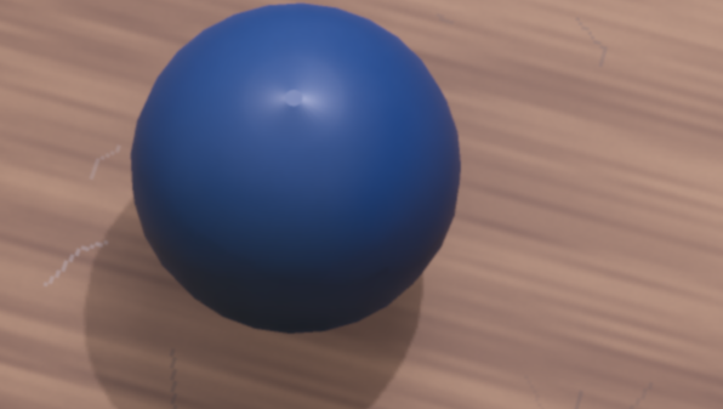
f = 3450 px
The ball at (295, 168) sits 22.2 in from the camera.
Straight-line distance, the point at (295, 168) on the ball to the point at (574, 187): 3 in.
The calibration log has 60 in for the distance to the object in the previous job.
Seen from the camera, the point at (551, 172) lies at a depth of 24.5 in.
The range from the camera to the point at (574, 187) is 24.5 in.
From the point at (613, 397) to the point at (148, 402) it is 3.2 in.
